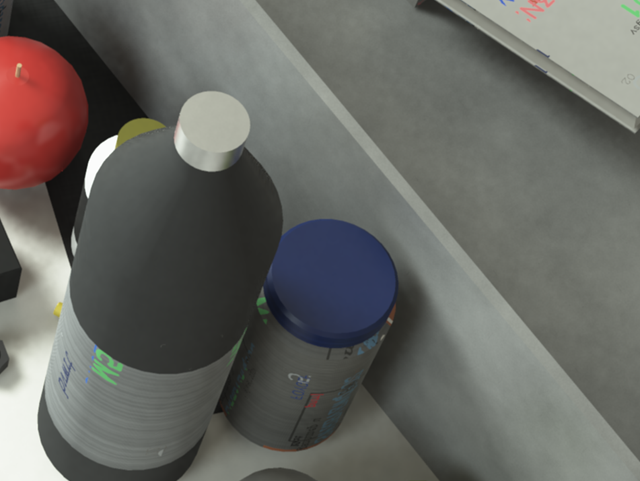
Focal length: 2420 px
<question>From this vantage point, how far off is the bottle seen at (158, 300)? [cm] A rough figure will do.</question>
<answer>That's 107 cm.</answer>
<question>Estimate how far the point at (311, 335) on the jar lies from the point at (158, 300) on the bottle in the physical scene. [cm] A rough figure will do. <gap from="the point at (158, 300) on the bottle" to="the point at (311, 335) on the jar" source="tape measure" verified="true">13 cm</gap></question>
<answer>Straight line: 13 cm.</answer>
